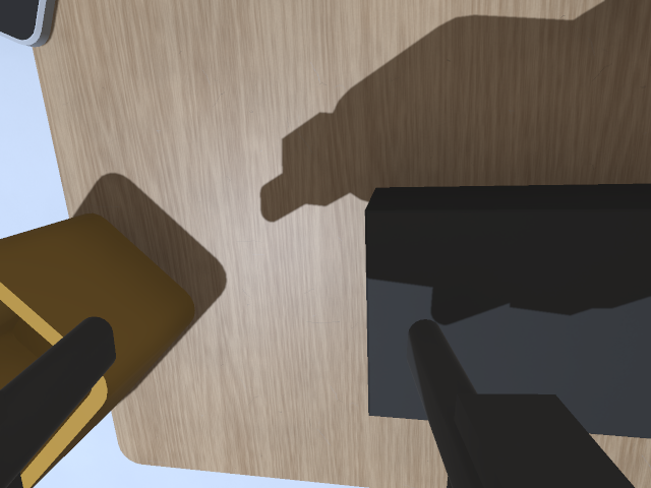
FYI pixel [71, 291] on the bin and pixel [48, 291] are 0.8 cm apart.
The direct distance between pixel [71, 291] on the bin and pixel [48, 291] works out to 0.8 cm.
